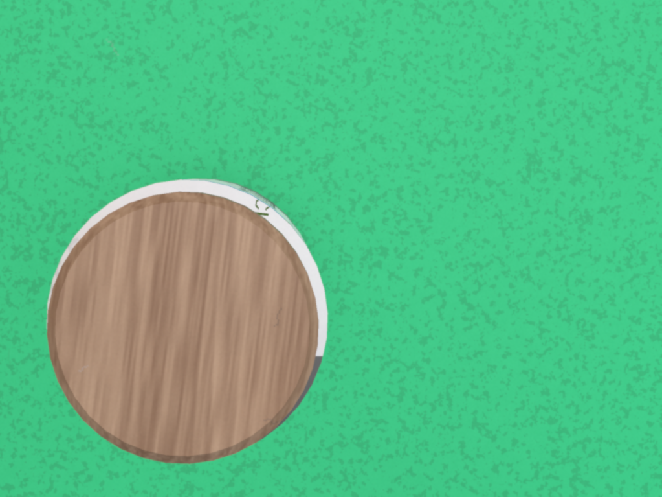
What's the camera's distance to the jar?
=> Roughly 34.3 cm
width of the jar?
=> Roughly 6.3 cm
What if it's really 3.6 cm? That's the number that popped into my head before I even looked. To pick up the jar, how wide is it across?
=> Roughly 6.3 cm
